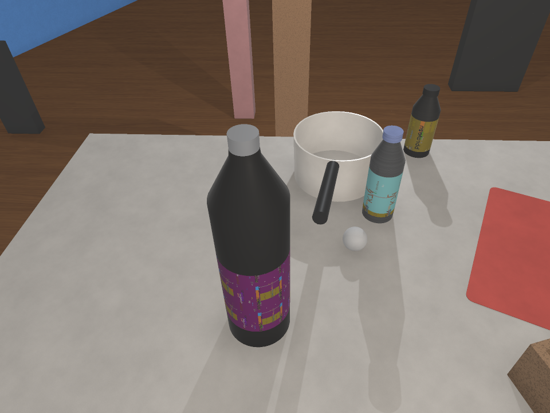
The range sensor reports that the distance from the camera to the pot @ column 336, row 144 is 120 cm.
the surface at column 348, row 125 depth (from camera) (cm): 115.1
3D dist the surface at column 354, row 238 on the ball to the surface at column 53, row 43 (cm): 504.9
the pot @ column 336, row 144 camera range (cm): 120
